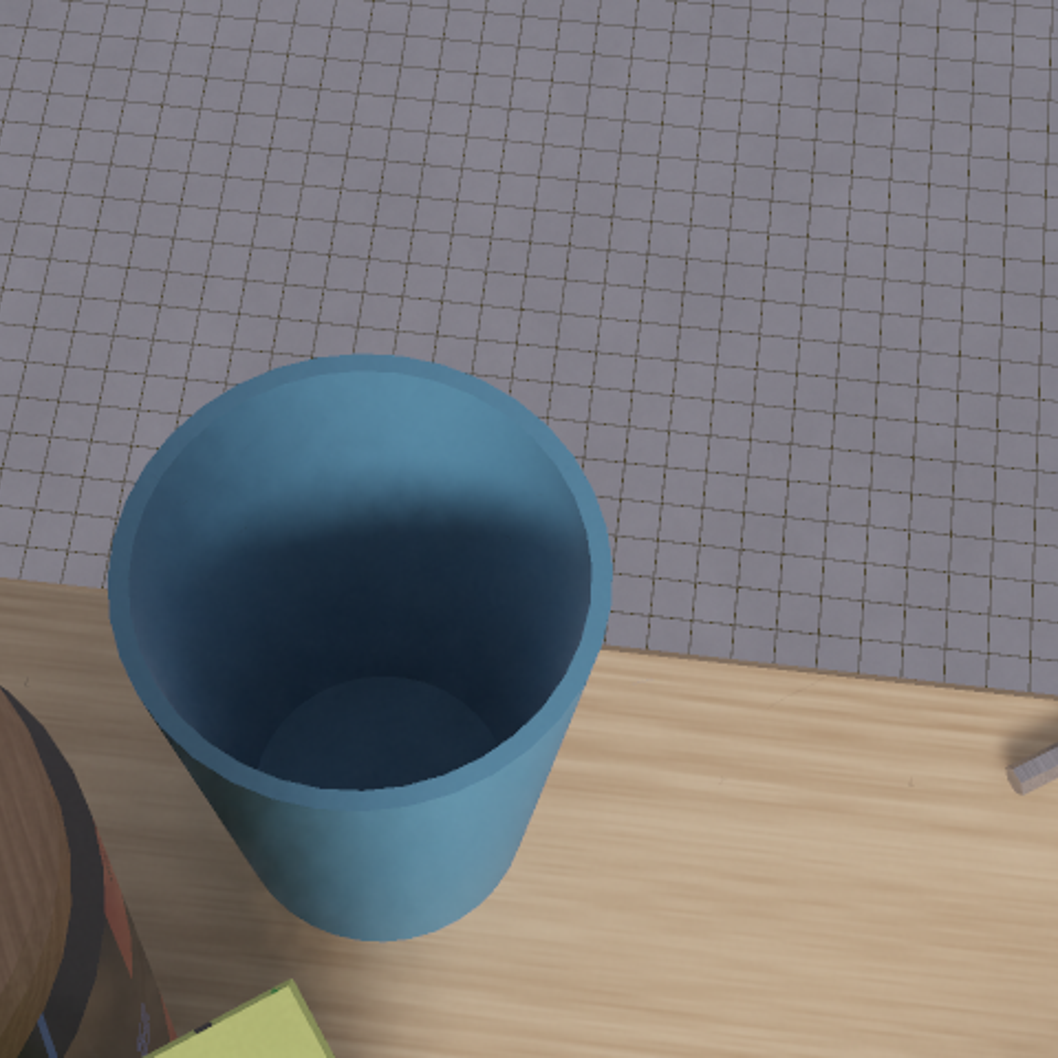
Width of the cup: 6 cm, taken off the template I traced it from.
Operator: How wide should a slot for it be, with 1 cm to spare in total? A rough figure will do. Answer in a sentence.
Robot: Going by the figure you gave, it's 7 cm.
